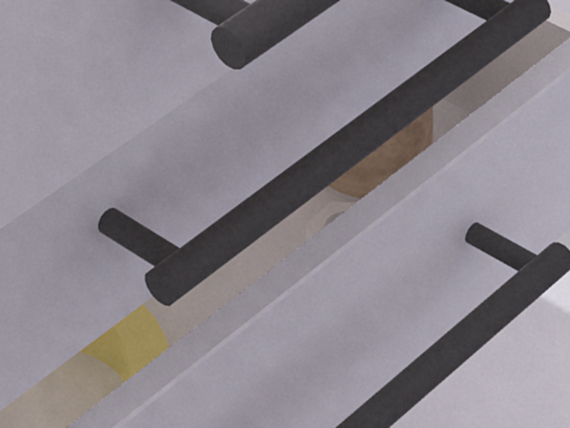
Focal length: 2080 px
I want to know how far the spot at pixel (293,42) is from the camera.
Depth: 0.6 m.
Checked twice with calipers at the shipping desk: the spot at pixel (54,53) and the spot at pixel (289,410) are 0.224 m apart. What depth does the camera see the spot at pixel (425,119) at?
The camera is 0.767 m from the spot at pixel (425,119).
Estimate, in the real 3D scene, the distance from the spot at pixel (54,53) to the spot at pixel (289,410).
I get 0.224 m.
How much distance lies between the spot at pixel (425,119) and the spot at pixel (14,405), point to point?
It comes to 0.184 m.
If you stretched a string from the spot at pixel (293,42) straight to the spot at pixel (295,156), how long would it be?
I get 0.042 m.
